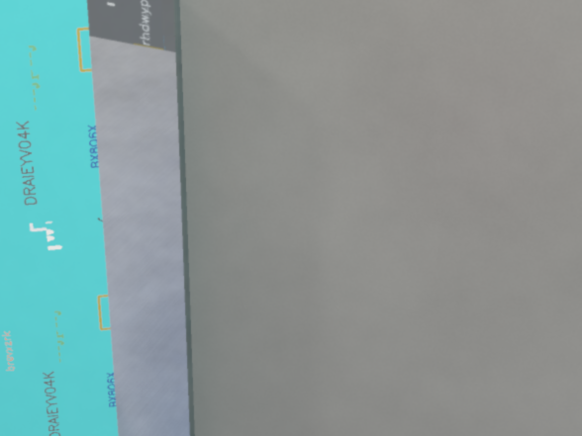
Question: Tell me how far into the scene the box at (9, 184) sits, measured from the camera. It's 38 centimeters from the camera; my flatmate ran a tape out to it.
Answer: According to the information above, 38 centimeters.

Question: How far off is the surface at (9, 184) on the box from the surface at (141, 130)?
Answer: 53.4 centimeters

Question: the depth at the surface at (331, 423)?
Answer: The depth is 47.5 centimeters.

